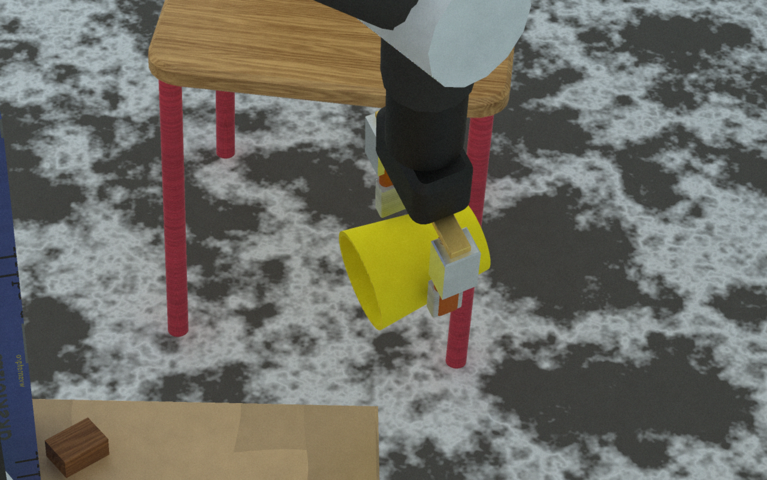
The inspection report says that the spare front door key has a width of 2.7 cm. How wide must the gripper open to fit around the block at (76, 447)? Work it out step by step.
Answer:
Depth ~ 120.1 cm
Edges: (51, 461), (102, 433)
Size in the image = sqrt((102 - 51)**2 + (461 - 433)**2) = 58 px
Focal length ~ 1920 px
Real size = depth * size in the image / focal length = 120.1 * 58 / 1920 = 3.6 cm
